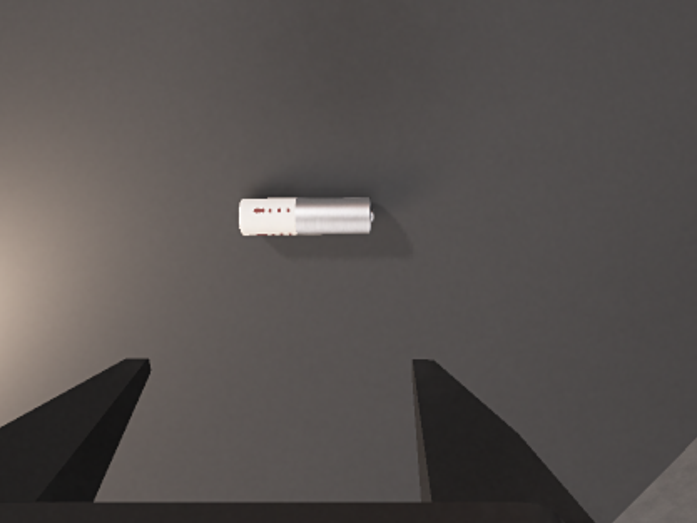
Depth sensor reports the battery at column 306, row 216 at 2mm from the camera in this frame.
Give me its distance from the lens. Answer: It looks closer to 227mm, so I'd double-check that 2mm.
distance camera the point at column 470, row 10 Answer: 200mm
